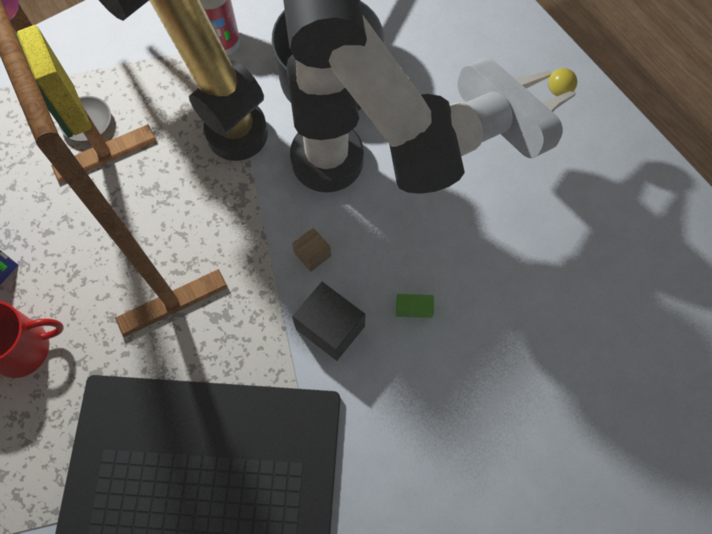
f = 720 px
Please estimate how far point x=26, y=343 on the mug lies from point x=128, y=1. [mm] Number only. 455
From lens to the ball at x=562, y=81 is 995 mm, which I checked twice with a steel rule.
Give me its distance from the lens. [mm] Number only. 995
